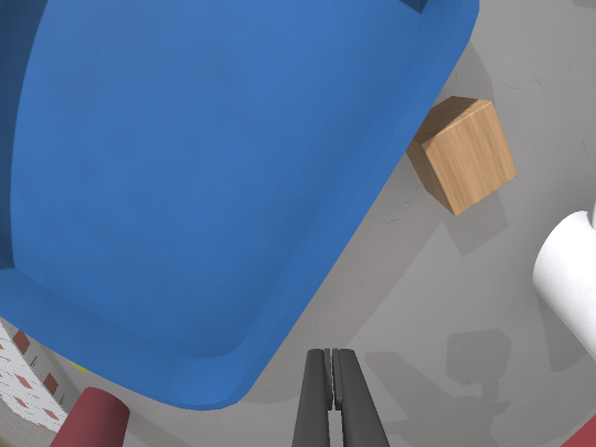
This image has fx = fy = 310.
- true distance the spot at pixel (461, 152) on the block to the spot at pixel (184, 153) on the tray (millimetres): 105
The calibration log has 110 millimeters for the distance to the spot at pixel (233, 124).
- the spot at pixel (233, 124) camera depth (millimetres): 110
